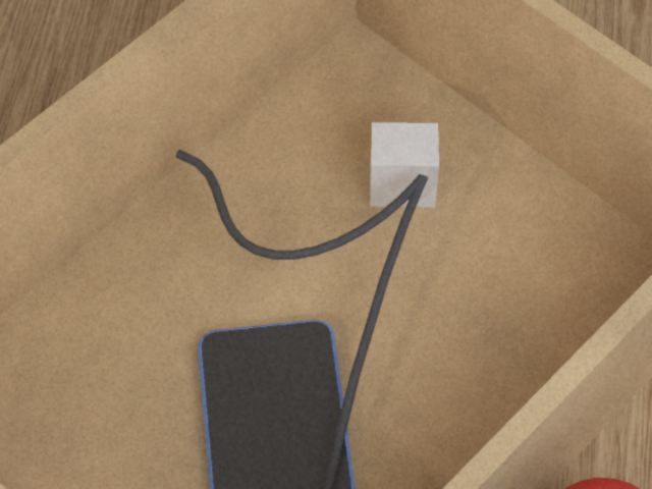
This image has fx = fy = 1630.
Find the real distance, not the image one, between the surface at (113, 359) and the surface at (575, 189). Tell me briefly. 0.286 metres
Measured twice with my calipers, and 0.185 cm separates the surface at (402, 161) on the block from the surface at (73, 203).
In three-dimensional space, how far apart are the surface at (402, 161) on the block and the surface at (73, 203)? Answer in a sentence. I think there's been a mix-up: it looks like 0.185 metres, not 0.185 cm.
